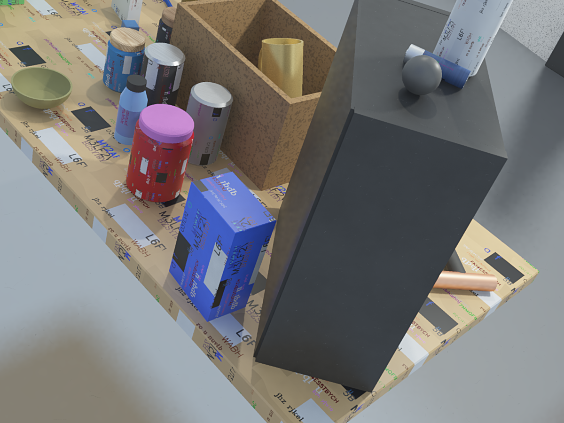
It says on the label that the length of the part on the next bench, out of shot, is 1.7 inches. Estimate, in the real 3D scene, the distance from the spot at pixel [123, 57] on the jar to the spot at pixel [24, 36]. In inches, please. 9.2 inches.
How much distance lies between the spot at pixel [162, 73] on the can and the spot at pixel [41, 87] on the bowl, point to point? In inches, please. 8.4 inches.
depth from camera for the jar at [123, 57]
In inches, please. 49.4 inches.
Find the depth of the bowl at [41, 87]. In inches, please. 49 inches.
